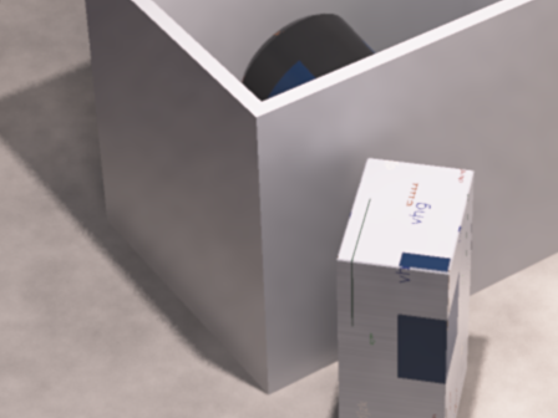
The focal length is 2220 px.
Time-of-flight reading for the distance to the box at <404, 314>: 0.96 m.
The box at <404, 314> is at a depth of 0.96 m.
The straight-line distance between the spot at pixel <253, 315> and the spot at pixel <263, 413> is 0.05 m.
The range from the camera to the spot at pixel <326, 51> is 1.08 m.
